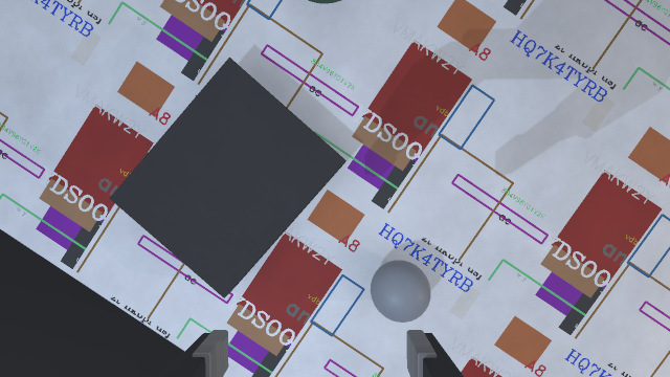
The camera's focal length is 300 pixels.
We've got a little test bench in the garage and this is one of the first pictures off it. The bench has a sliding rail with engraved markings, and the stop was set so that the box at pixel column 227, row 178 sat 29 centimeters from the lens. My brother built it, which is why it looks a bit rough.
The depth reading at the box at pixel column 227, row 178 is 29 centimeters.
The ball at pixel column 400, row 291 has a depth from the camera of 27.5 centimeters.
